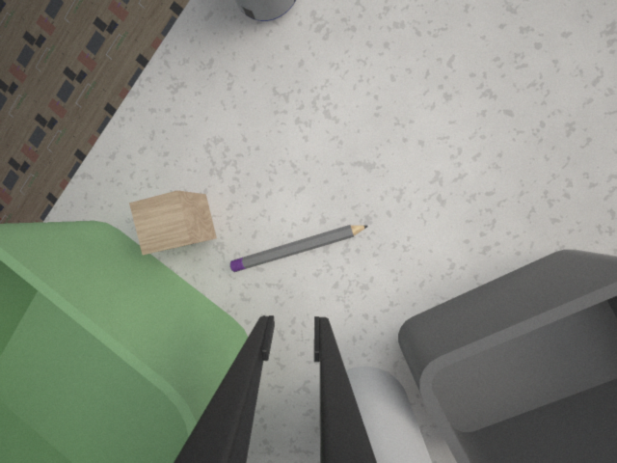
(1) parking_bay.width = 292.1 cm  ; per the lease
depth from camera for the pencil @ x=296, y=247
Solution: 19.6 cm
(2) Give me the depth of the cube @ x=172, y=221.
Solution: 17.7 cm
